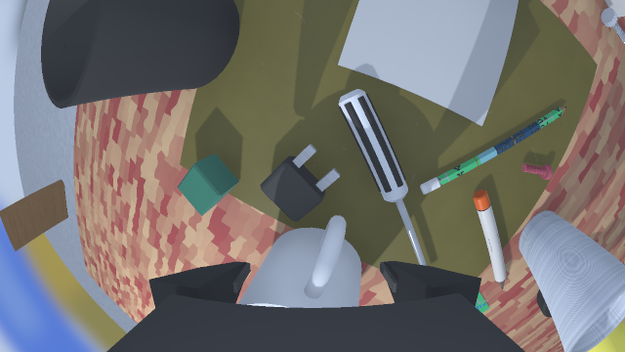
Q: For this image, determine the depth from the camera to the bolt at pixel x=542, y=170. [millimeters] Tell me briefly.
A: 125 millimetres.
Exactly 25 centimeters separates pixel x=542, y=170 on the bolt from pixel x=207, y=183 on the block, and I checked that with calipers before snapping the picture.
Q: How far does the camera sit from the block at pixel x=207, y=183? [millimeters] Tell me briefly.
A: 162 millimetres from the camera.
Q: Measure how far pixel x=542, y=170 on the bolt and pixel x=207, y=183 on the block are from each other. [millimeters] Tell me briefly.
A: 250 millimetres, going by the figure you gave.
